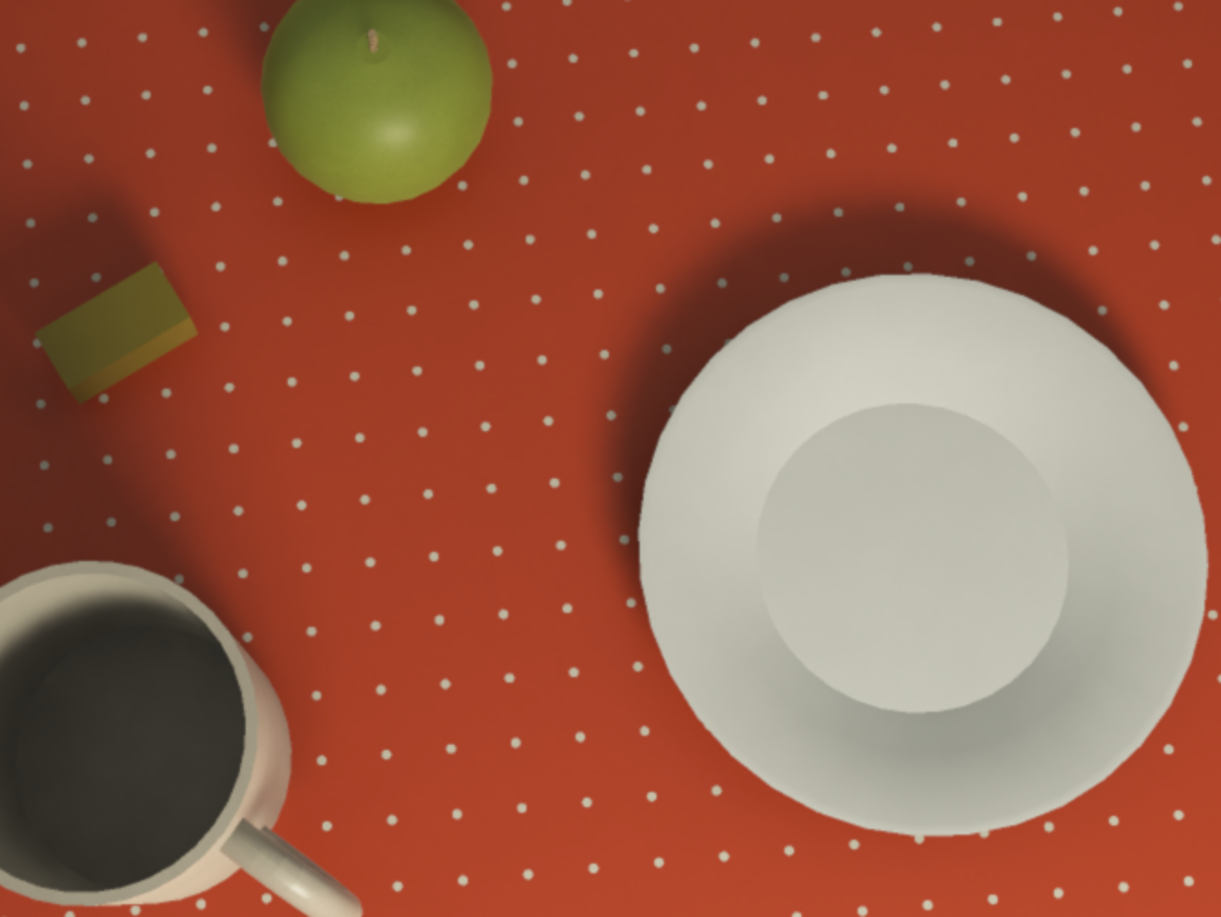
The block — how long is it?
about 4 cm
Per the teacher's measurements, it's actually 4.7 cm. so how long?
4.7 cm
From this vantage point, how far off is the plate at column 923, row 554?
about 75.7 cm
